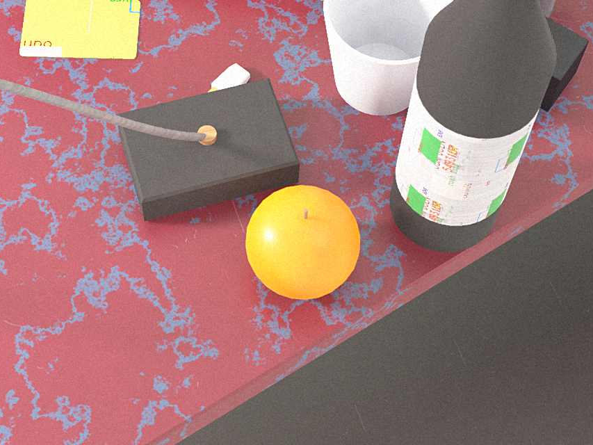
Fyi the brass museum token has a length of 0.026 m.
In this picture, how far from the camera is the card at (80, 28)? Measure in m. Around 0.94 m
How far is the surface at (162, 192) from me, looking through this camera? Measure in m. Around 0.845 m
